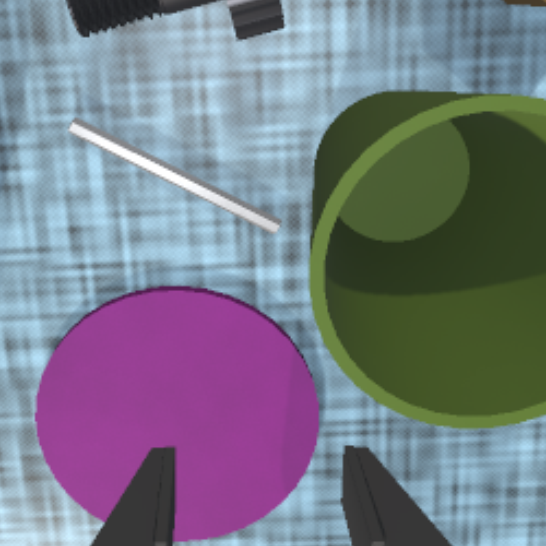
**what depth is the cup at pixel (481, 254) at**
8.2 inches.

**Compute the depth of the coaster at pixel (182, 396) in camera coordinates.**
9.8 inches.

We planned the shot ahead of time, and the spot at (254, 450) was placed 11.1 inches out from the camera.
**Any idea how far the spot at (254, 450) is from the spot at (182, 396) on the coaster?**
1.4 inches.

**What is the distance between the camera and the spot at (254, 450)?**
11.1 inches.

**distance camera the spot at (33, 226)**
9.8 inches.

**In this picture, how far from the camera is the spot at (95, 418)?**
10.7 inches.

